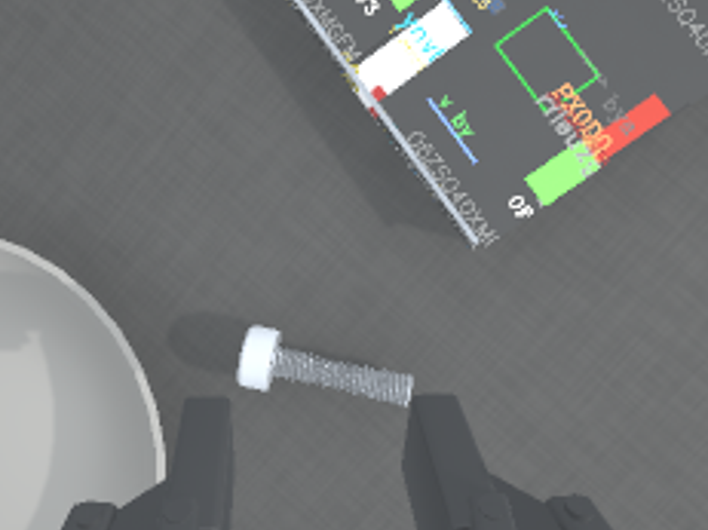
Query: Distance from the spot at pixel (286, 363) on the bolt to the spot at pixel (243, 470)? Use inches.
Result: Approx. 2 in
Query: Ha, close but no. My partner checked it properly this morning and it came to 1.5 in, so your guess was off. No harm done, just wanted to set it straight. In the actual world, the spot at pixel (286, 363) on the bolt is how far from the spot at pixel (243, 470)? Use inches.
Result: 1.5 in
